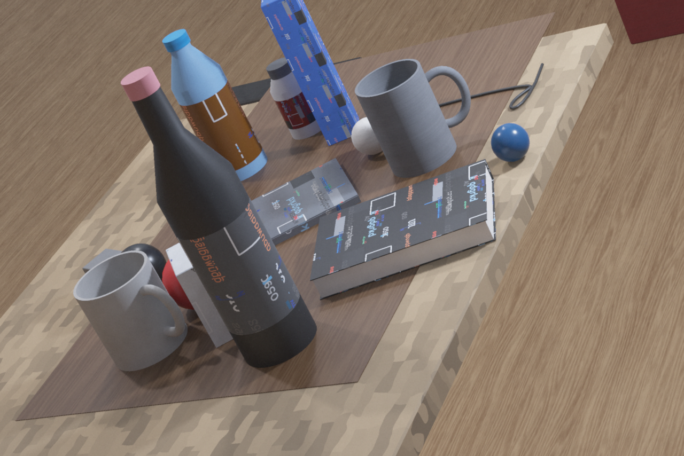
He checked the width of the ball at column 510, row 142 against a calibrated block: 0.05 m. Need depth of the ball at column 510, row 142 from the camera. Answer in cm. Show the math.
Real span = 5.0 cm (from the question)
Edges: (496, 156), (523, 128)
Apparent span = √((523 - 496)² + (156 - 128)²) = 39 px
Focal length ≈ 1570 px
Depth = focal length · real span / apparent span = 1570 · 5.0 / 39 = 201.3 cm
